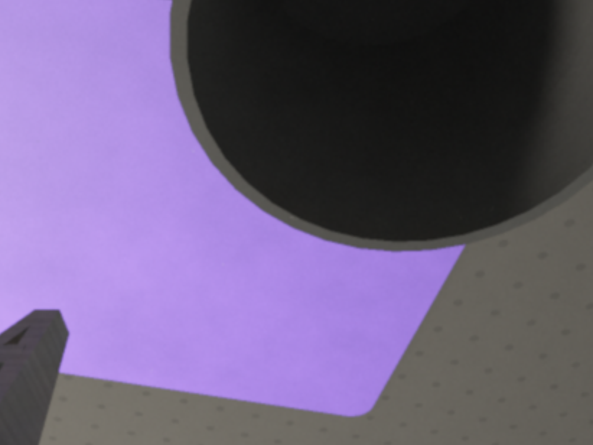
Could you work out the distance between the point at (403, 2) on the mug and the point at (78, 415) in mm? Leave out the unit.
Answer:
297
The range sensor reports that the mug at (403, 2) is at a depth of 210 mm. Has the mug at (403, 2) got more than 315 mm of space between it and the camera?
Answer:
No
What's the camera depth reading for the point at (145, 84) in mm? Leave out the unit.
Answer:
239
